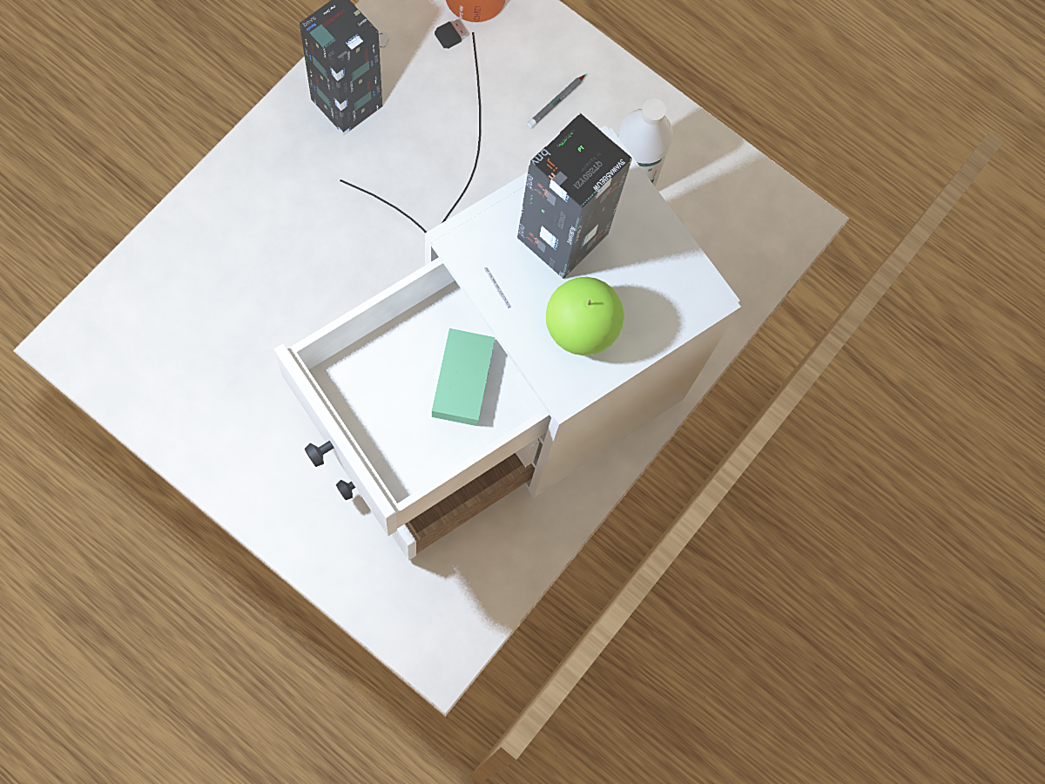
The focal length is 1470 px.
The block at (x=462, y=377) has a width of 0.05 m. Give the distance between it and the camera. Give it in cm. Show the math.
Physical span = 5.0 cm (as stated)
Edge pixels: (440, 372), (486, 381)
Span in pixels = √((486 - 440)² + (381 - 372)²) = 47 px
Depth = focal length × physical span / span in pixels = 1470 × 5.0 / 47 = 156.4 cm
